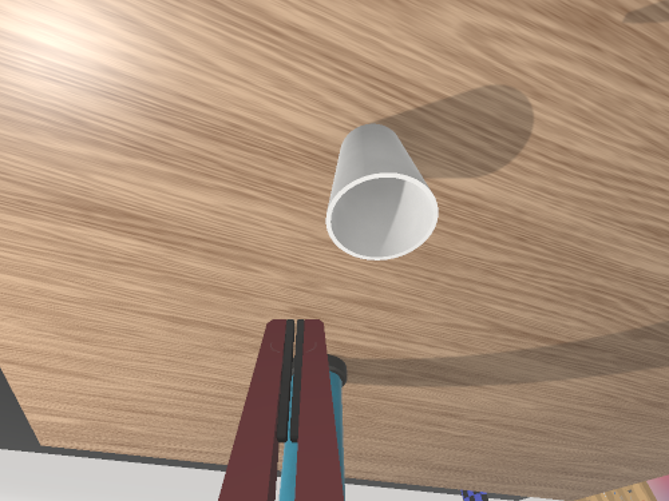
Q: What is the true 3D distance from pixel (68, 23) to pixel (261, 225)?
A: About 7.5 inches
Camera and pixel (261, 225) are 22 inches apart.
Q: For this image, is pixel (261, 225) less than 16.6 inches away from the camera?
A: Nope
